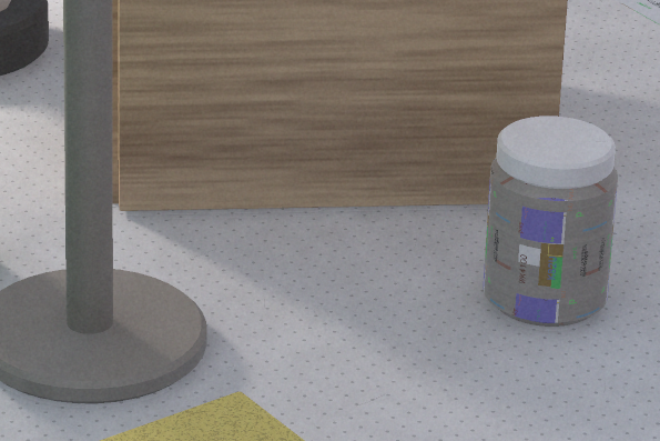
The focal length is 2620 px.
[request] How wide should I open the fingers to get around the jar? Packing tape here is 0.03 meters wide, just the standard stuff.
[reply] Measured across, the jar comes to 0.07 meters.
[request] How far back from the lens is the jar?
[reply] The camera is separated from the jar by 1.43 meters.
